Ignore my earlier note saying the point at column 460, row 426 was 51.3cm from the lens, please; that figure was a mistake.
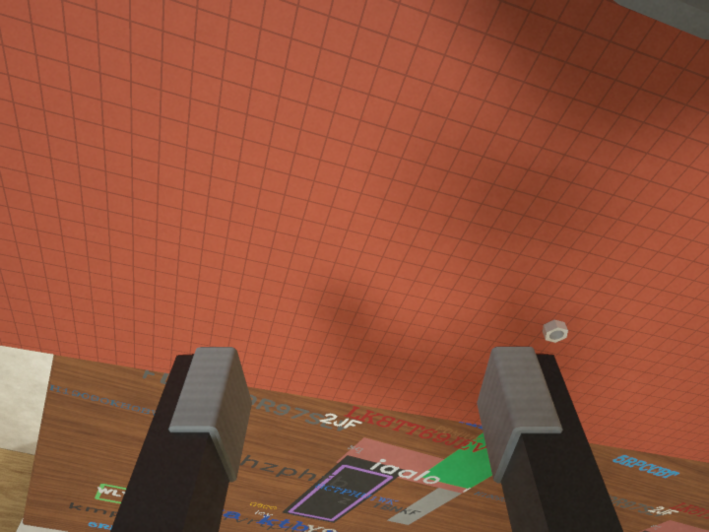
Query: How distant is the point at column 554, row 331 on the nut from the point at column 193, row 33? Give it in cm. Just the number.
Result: 19.5
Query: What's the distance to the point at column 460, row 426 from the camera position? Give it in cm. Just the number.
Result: 28.3
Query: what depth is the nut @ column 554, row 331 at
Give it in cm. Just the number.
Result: 22.2
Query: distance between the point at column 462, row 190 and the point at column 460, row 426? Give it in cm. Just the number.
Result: 17.2
